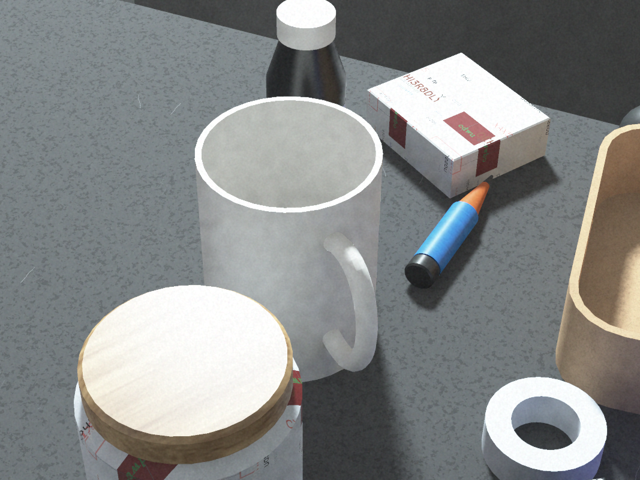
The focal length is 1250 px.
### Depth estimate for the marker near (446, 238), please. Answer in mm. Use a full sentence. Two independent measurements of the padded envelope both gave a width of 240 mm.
The distance between the lens and the marker near (446, 238) is 673 mm.

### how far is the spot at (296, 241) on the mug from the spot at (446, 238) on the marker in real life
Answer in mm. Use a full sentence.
The Euclidean distance from the spot at (446, 238) on the marker to the spot at (296, 241) on the mug measures 142 mm.

